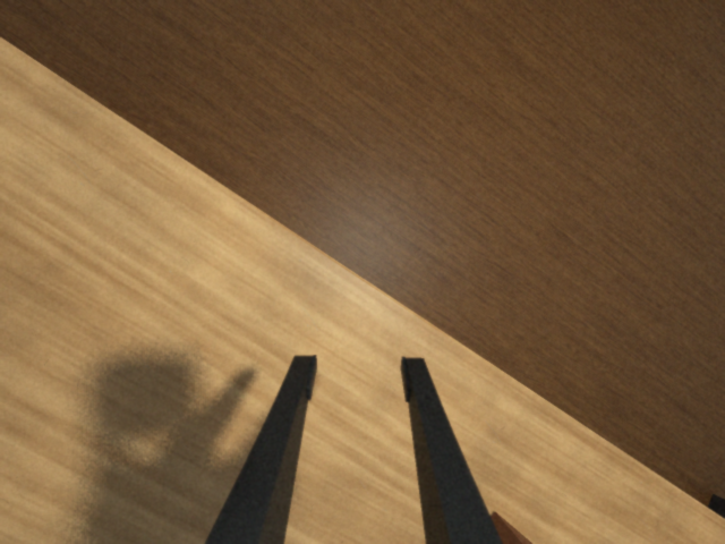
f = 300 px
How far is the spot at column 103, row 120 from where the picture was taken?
about 7.5 inches
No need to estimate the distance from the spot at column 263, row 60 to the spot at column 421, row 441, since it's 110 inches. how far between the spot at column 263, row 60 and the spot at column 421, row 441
110 inches
